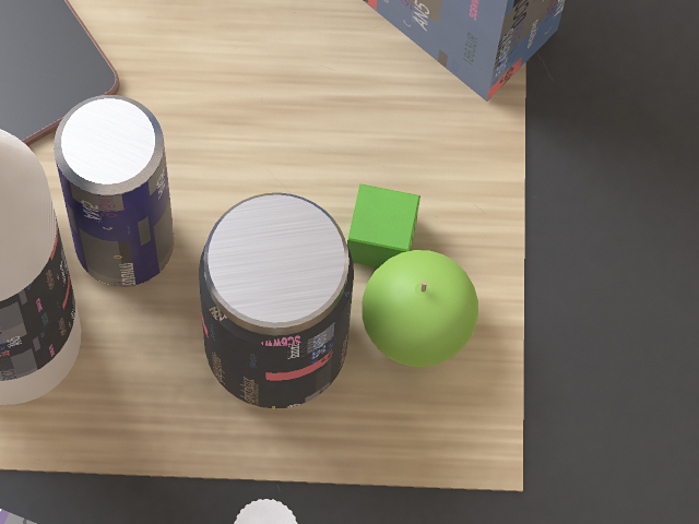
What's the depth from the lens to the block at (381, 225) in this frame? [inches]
About 47.5 inches.
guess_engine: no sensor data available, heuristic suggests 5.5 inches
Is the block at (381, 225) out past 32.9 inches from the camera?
Yep.
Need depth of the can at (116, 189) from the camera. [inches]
About 43.4 inches.
